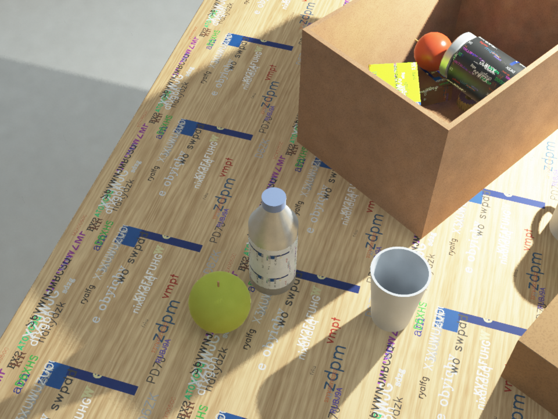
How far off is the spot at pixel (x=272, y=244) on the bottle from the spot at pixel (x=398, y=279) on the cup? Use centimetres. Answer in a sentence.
It's about 18.1 centimetres.

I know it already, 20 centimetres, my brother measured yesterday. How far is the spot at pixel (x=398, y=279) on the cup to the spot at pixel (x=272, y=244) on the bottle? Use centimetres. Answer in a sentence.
I get 20 centimetres.

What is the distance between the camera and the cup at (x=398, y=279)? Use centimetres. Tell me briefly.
Depth: 116.8 centimetres.

